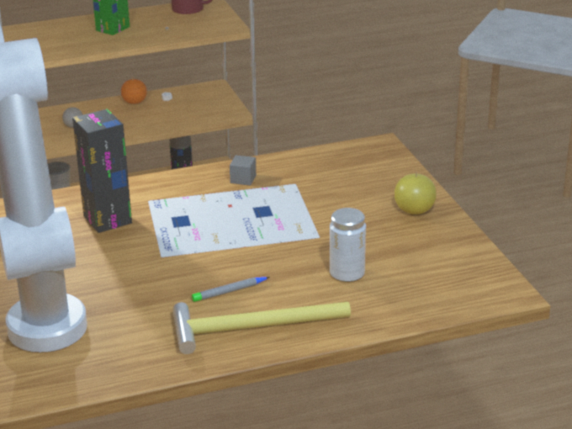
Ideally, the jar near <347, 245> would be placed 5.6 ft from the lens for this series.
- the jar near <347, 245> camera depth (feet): 7
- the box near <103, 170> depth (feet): 7.5
